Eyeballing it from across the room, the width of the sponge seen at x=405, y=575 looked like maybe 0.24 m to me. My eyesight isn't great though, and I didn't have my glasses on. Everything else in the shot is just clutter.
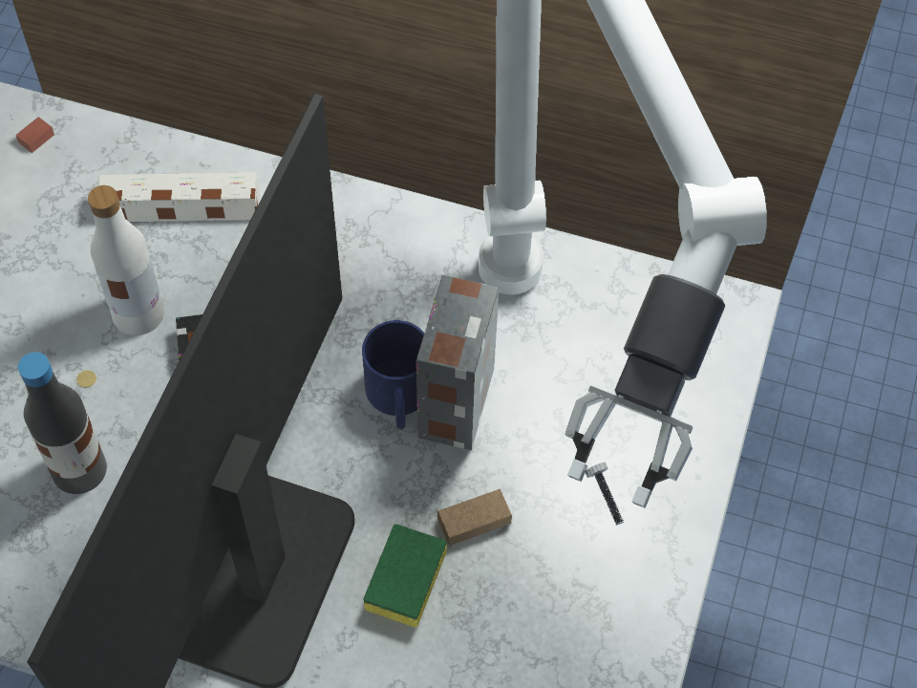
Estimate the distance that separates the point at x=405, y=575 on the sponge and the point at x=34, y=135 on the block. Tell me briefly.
About 0.74 m.

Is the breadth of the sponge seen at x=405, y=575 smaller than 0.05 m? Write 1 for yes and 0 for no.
0

